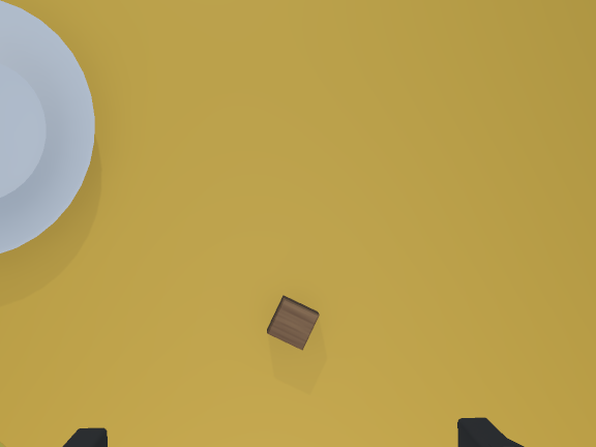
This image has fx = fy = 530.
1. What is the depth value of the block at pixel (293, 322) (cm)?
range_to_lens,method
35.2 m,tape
That 35.2 m doesn't fit this picture. I'd estimate 35.2 centimetres.
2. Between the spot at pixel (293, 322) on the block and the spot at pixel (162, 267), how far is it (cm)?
approximately 9.8 centimetres
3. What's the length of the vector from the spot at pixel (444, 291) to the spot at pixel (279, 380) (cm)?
approximately 13 centimetres
